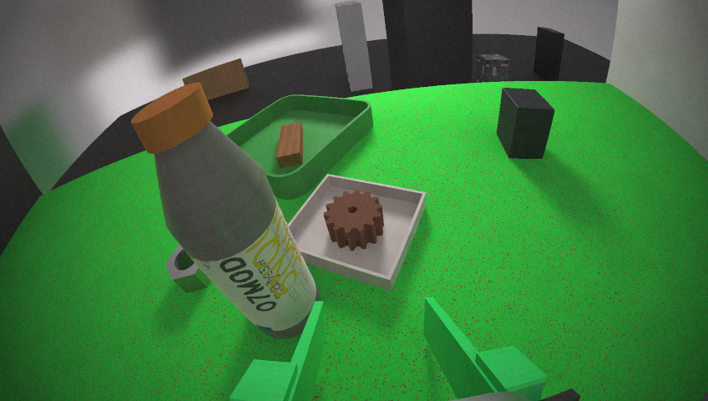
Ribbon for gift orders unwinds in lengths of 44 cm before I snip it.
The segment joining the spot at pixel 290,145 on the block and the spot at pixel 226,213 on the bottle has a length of 22.1 cm.
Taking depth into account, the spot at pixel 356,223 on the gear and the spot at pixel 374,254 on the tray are 2.7 cm apart.
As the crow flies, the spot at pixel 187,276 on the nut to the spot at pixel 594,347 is 29.4 cm.
